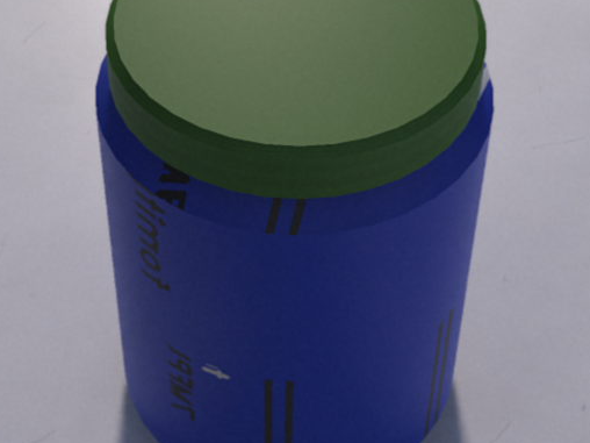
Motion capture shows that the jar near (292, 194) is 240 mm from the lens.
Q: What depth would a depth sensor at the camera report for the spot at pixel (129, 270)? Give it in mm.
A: 274 mm
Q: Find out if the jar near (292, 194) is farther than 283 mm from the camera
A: No
